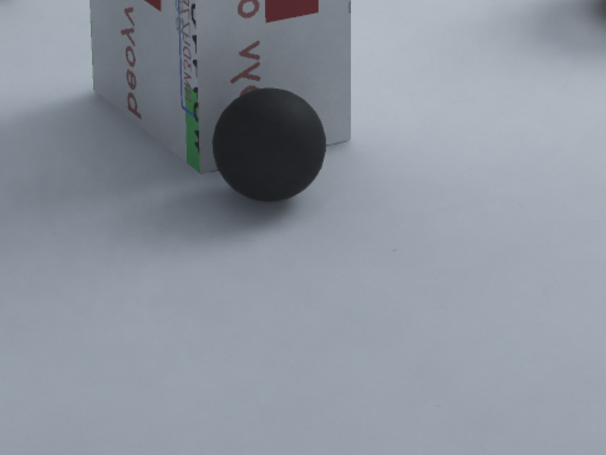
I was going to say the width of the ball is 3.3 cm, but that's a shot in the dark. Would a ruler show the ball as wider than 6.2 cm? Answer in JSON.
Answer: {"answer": false}
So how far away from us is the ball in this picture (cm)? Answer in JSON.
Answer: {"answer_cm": 90.9}
